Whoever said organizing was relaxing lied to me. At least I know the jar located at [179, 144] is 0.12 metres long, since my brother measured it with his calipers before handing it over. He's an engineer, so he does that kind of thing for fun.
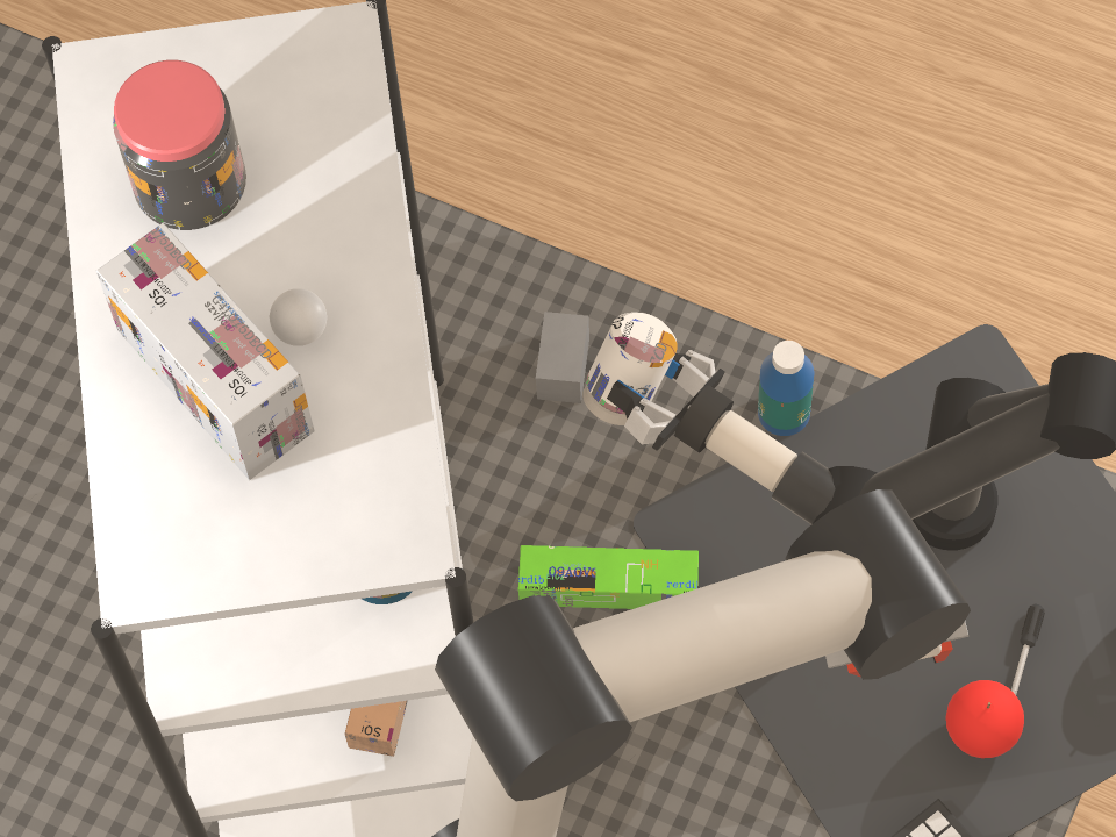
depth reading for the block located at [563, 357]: 2.73 metres
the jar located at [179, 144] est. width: 0.08 metres
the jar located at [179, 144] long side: 0.12 metres
